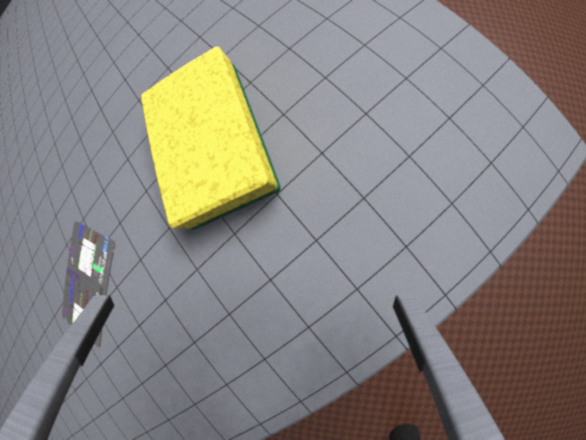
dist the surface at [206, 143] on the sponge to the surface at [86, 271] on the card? Estimated: 5.7 inches.
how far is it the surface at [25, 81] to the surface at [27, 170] Somewhere around 5.8 inches.
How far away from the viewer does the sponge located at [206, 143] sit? Looks like 5.6 inches.
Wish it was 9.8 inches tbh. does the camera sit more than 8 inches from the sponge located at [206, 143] No.
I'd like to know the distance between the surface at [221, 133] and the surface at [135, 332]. I'd say 5.6 inches.
